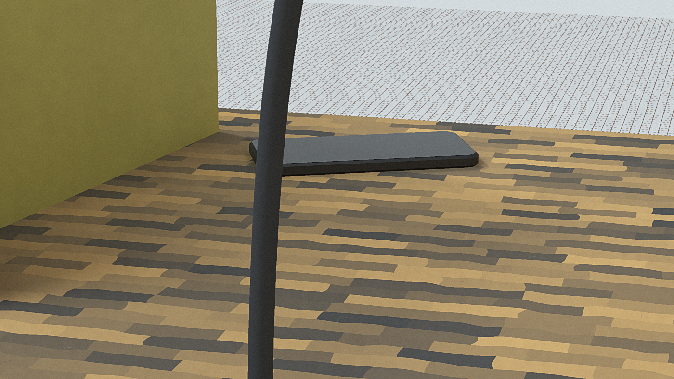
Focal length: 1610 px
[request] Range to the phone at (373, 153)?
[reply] 1.022 meters.
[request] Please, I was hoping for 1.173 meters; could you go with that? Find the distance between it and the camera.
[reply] 1.022 meters.
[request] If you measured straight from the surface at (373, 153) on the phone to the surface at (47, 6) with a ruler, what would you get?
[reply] 0.233 meters.
